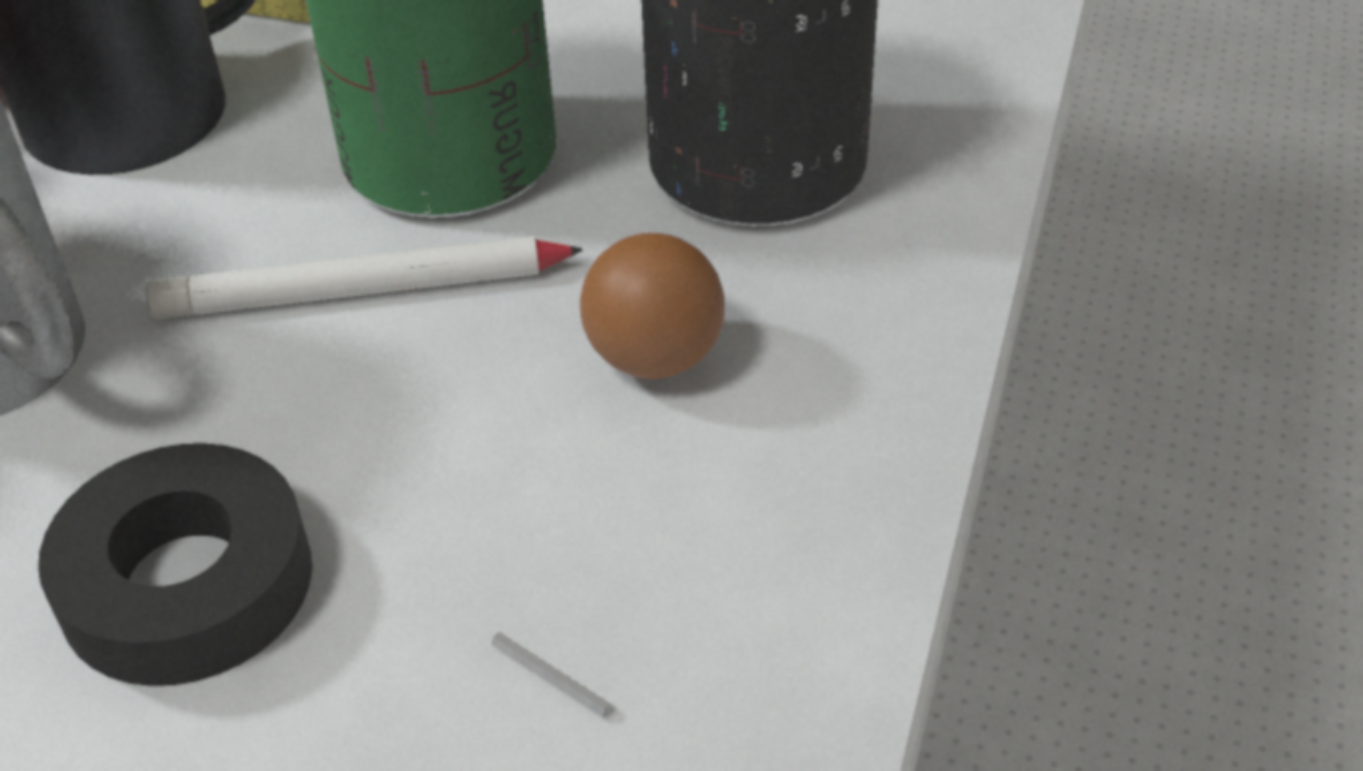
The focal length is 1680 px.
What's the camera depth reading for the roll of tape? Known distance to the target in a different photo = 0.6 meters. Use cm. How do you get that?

Actual size ~ 6.5 cm
Edges: (55, 616), (299, 512)
Apparent size = sqrt((299 - 55)**2 + (616 - 512)**2) = 265 px
Distance = focal length * actual size / apparent size = 1680 * 6.5 / 265 = 41.2 cm
